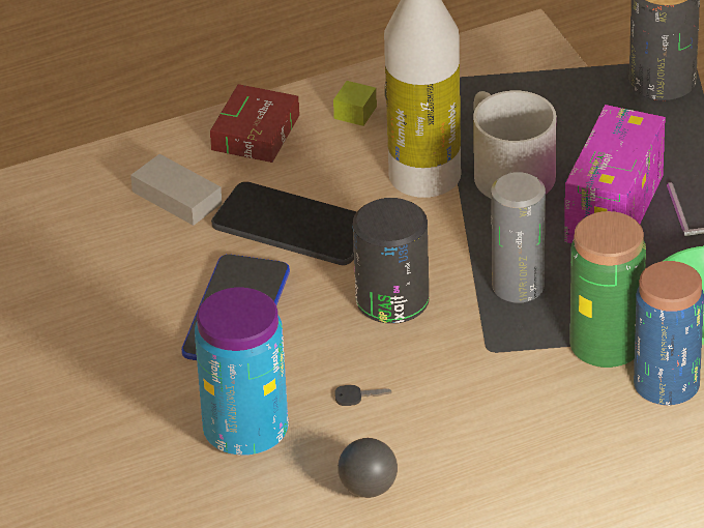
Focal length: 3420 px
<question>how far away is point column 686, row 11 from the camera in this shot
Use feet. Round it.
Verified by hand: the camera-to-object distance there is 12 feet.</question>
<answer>Using the given value, 12 feet.</answer>
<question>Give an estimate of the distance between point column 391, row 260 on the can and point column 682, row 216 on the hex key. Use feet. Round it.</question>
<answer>Straight line: 1 foot.</answer>
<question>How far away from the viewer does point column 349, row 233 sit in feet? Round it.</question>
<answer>12 feet.</answer>
